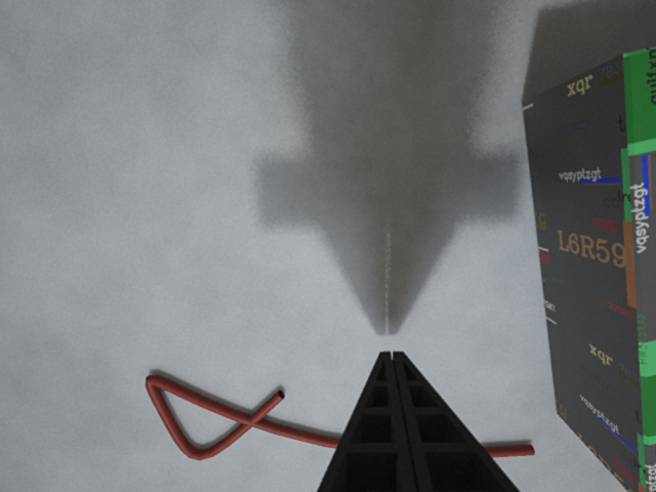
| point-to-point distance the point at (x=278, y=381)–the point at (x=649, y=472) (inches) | 4.8 |
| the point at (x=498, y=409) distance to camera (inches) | 5 |
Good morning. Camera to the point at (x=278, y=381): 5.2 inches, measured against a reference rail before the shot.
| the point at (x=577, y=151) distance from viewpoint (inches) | 3.3 |
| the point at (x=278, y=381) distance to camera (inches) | 5.2 |
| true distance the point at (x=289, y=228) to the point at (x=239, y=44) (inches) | 2.5 |
